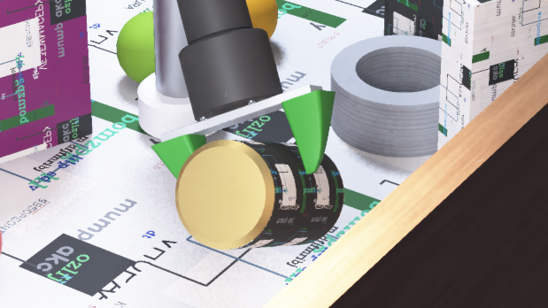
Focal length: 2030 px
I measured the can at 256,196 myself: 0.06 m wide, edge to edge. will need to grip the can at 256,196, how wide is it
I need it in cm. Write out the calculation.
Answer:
Actual span ≈ 6.0 cm (as stated)
Answer: 6.0 cm
